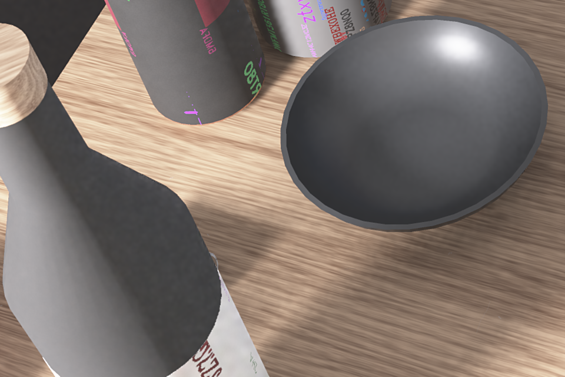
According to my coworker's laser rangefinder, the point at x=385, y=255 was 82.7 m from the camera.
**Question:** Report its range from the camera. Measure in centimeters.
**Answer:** About 82.7 centimetres, going by the photo. Is 82.7 m a typo?

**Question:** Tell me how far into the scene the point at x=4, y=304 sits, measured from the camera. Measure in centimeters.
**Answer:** around 86.4 centimetres

